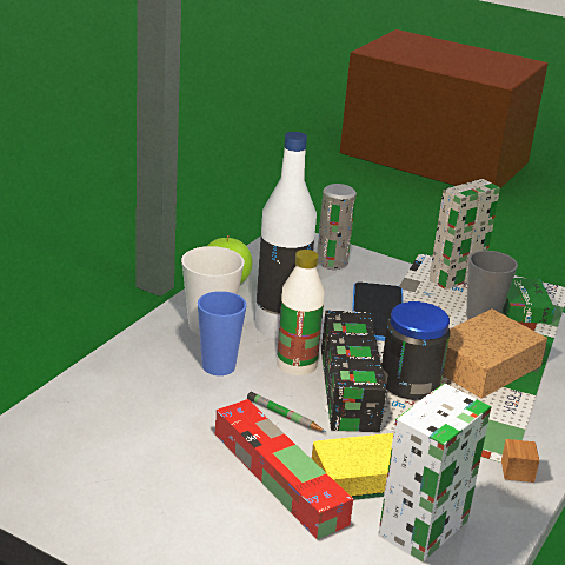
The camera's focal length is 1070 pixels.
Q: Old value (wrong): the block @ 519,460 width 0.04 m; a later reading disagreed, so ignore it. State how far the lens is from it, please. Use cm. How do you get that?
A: Real span ≈ 4.3 cm
Edge pixels: (501, 458), (538, 462)
Apparent span = √((538 − 501)² + (462 − 458)²) = 37 px
Distance from the camera = focal length × real span ÷ apparent span = 1070 × 4.3 ÷ 37 = 124.4 cm
